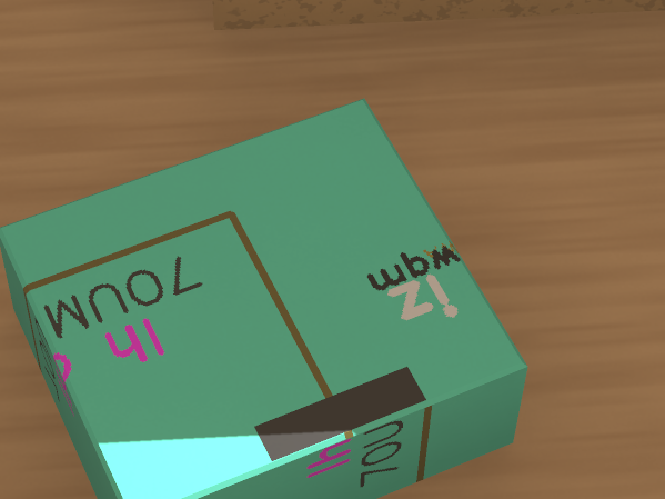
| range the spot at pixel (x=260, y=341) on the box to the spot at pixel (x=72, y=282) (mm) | 37 |
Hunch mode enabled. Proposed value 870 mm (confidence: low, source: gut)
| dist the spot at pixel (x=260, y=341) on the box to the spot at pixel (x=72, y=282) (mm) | 37 |
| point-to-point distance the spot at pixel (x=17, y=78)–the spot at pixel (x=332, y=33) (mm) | 71 |
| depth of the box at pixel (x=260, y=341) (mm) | 351 |
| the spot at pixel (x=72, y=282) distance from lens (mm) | 357 |
